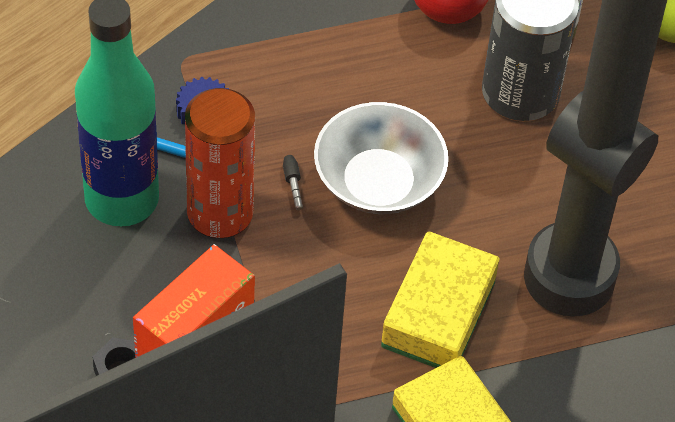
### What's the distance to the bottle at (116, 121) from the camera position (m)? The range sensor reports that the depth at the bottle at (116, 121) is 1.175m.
1.175m.

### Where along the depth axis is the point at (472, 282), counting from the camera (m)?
1.214m.

